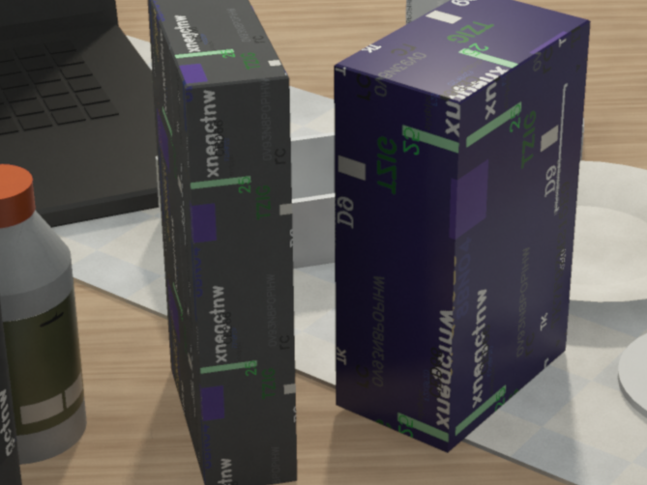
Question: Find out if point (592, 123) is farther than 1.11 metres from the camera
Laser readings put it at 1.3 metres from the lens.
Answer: yes

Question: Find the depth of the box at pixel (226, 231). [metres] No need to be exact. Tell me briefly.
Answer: 0.85 metres from the camera.

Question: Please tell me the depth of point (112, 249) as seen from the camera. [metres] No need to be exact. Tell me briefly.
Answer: Depth: 1.14 metres.

